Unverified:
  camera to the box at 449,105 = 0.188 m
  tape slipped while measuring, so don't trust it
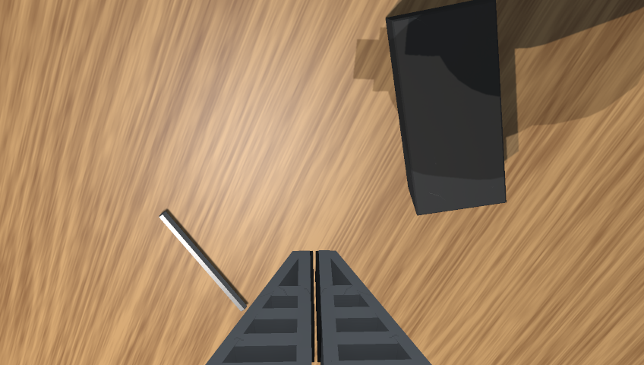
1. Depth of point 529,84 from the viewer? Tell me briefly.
Somewhere near 0.244 m.
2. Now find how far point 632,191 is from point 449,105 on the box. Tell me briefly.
Estimated: 0.138 m.
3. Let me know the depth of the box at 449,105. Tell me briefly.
0.211 m.
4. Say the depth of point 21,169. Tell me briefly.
0.28 m, roughly.
